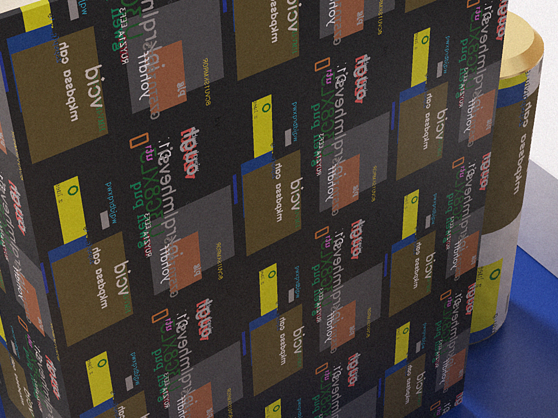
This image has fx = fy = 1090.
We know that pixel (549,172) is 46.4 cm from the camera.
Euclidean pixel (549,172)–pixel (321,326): 16.8 cm.
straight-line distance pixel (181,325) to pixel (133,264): 3.1 cm.
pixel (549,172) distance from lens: 46.4 cm.
